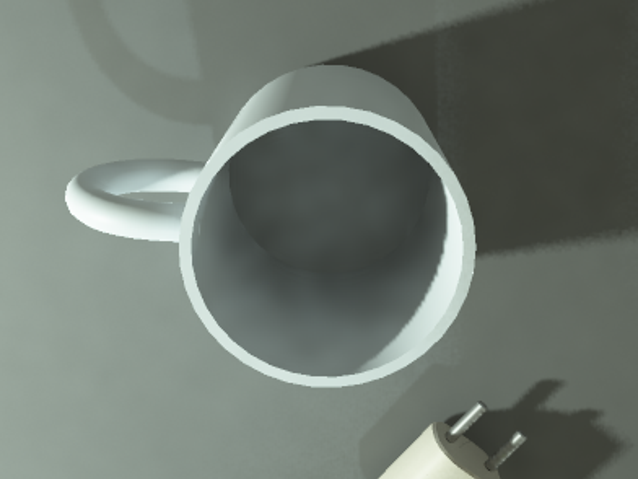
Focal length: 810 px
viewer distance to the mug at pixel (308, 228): 11 in
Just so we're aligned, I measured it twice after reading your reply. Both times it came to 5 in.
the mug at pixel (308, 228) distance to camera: 5 in
